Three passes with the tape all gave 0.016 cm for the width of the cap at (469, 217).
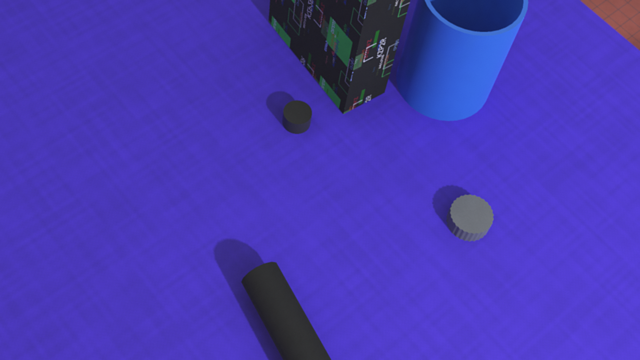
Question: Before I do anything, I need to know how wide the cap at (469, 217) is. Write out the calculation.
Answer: 0.016 cm can't be right, so I'll go by the picture.
Distance ≈ 56.6 cm
Opposite edges: (450, 206), (488, 229)
Size in the image = √((488 − 450)² + (229 − 206)²) = 44 px
Focal length ≈ 870 px
True size = distance × size in the image / focal length = 56.6 × 44 / 870 = 2.9 cm
